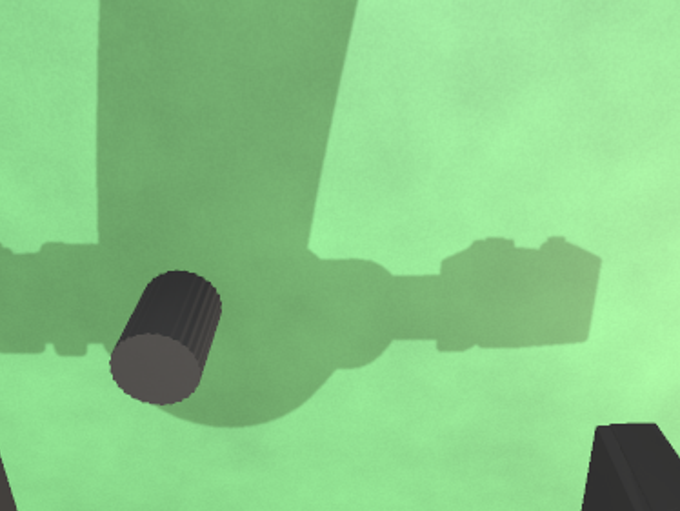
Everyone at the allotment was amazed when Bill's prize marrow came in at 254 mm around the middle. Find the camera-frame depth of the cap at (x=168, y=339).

approximately 166 mm

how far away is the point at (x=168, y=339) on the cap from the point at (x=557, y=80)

approximately 109 mm

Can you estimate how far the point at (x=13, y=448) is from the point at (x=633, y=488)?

approximately 193 mm

